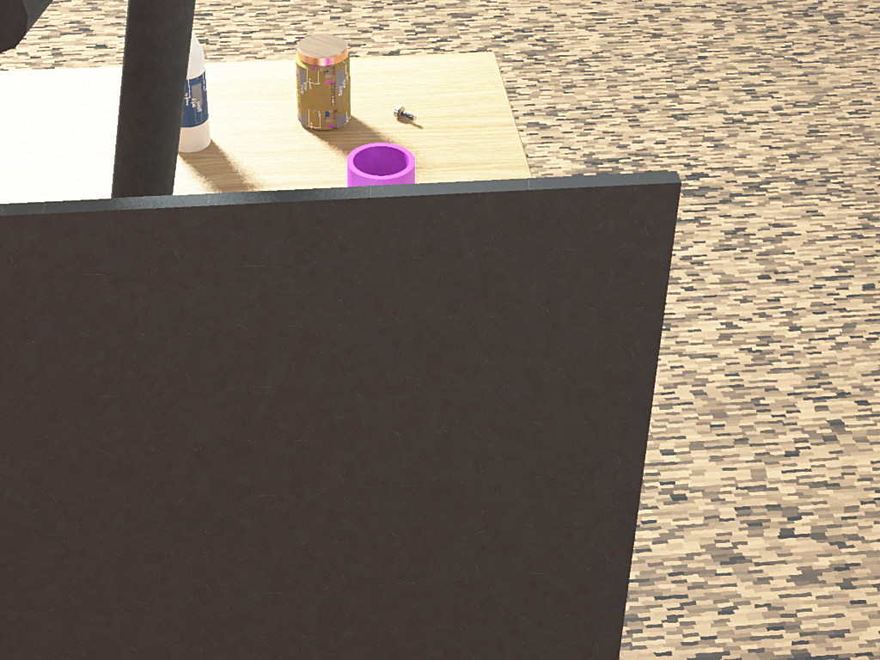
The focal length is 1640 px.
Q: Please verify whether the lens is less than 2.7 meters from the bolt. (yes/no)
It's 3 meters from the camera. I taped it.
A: No
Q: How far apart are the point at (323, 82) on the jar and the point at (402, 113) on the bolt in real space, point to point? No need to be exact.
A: Straight line: 0.2 meters.
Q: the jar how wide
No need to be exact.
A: 0.1 meters
